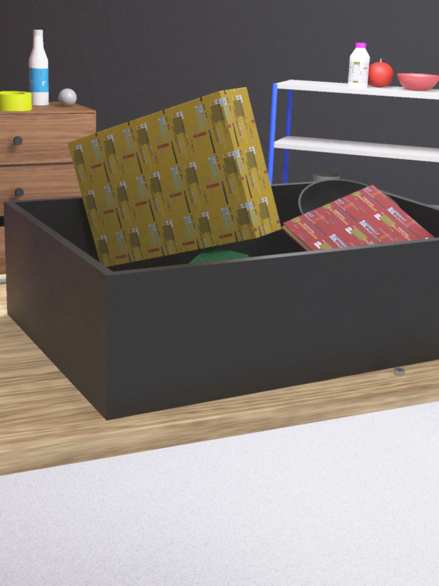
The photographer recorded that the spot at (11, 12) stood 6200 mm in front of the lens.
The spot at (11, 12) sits 6200 mm from the camera.
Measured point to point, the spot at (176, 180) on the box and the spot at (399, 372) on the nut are 469 mm apart.
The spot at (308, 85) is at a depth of 3332 mm.
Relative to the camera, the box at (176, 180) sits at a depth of 1487 mm.
